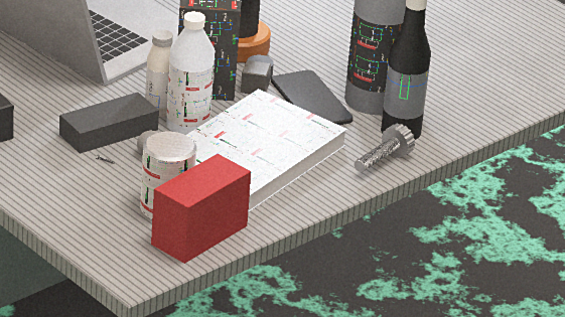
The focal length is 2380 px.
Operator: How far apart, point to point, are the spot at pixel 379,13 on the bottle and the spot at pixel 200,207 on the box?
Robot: 0.47 metres
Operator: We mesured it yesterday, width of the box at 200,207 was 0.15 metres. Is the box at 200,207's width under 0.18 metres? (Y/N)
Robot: Y
